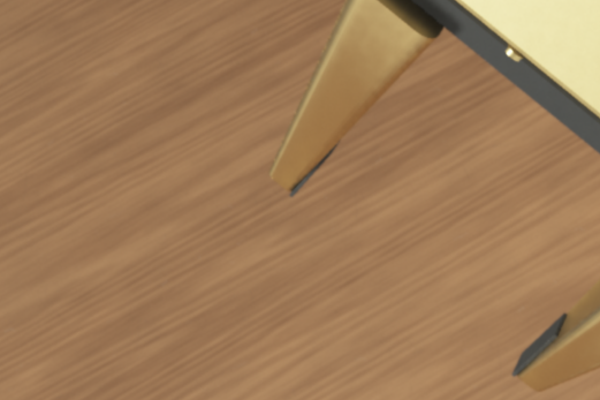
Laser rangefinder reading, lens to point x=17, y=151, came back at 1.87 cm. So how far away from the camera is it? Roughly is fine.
It looks closer to 1.87 m, so I'd double-check that 1.87 cm.

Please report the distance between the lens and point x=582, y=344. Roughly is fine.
0.5 m

